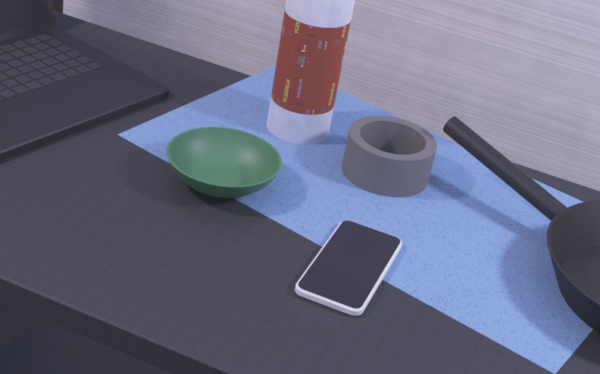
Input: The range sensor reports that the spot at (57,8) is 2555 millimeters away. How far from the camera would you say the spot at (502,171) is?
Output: It's 839 millimeters away.
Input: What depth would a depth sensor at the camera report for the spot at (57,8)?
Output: The camera is 2555 millimeters from the spot at (57,8).
